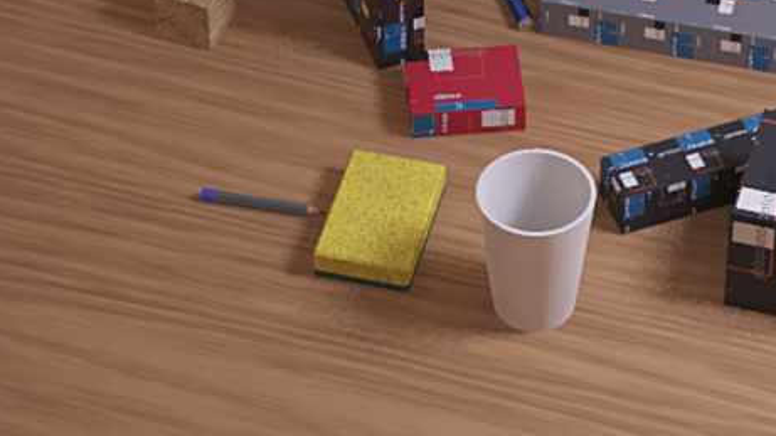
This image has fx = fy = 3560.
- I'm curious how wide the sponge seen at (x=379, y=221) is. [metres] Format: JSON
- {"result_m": 0.08}
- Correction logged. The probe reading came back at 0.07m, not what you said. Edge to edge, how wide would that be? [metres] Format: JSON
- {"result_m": 0.07}
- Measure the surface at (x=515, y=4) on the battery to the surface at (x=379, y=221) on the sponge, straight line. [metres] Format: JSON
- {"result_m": 0.25}
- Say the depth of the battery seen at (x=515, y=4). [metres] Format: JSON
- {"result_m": 2.59}
